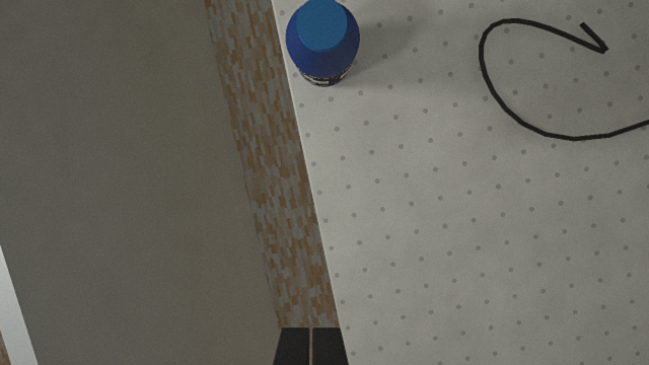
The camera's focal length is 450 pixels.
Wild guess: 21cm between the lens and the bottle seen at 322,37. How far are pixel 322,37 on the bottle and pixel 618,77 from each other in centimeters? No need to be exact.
~33cm
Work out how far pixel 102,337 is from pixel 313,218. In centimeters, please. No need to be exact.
~81cm
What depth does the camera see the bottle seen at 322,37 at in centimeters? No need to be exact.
~26cm
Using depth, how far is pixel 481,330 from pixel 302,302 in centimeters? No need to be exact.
~84cm
